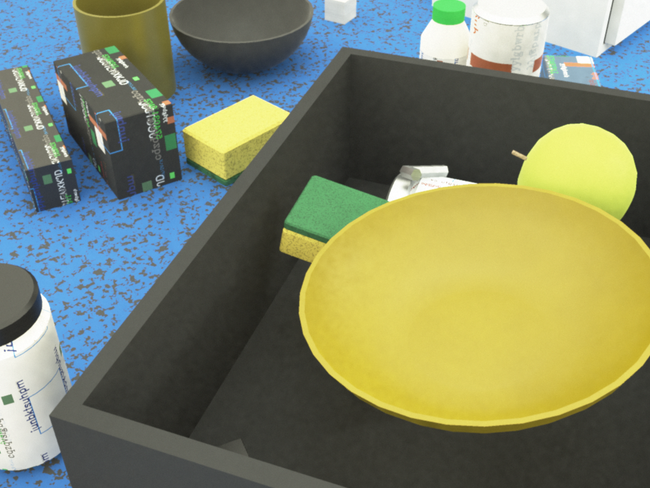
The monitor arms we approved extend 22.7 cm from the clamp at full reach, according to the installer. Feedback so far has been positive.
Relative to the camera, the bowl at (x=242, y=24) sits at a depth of 94.7 cm.
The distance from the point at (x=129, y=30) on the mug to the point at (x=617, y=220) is 50.3 cm.
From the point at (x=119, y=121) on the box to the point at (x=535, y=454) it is 40.3 cm.
